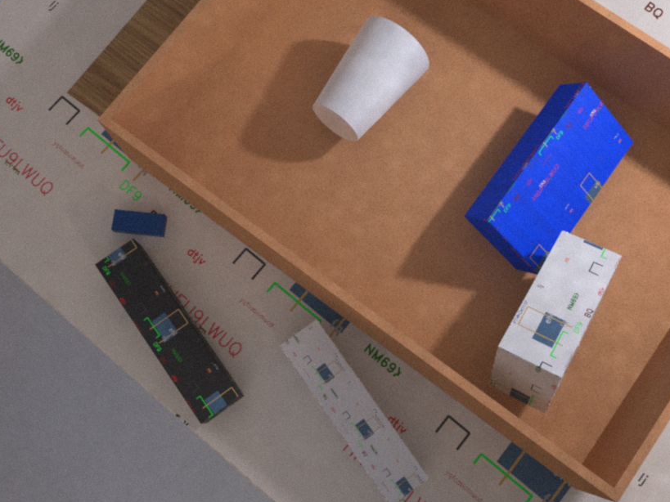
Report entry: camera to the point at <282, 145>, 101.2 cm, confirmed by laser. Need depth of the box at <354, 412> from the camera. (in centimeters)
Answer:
90.1 cm
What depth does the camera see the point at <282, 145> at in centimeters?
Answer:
101.2 cm
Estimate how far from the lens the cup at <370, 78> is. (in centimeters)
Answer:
93.1 cm
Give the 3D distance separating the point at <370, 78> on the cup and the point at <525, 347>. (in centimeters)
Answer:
37.4 cm
